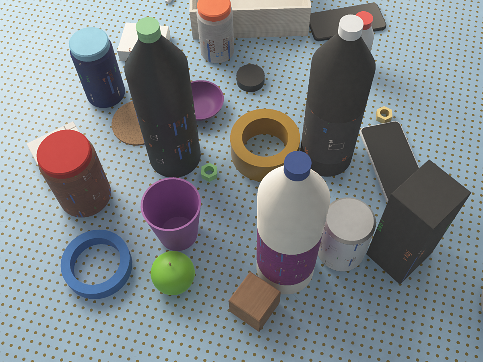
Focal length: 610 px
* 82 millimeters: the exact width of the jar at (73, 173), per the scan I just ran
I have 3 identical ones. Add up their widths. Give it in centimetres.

24.6 cm

